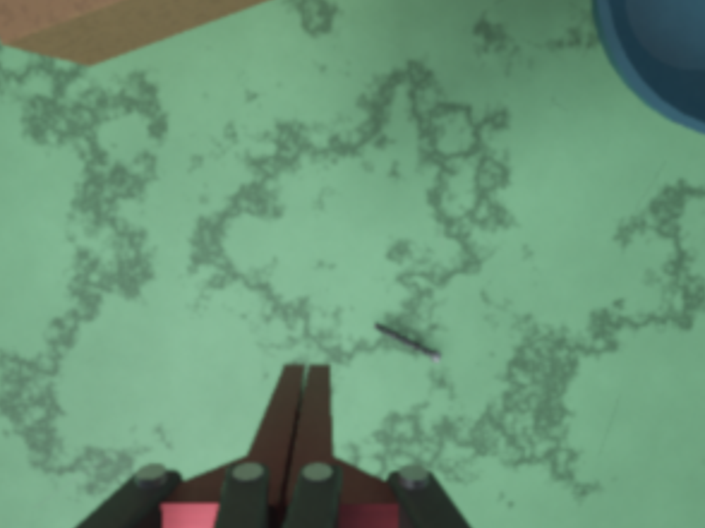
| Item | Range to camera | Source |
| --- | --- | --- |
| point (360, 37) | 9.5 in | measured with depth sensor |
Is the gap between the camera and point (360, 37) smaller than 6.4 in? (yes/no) No.
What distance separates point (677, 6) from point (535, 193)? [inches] 3.8
